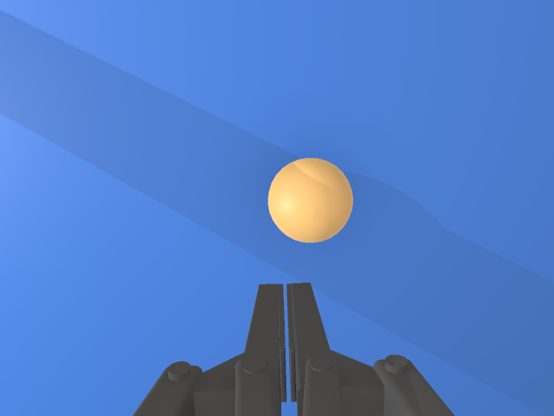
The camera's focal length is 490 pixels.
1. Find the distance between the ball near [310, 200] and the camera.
approx. 22.5 centimetres
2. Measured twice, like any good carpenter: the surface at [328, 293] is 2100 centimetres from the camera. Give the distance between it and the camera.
That 2100 centimetres doesn't fit this picture. I'd estimate 28.5 centimetres.
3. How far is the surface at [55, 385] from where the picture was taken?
approx. 31.1 centimetres
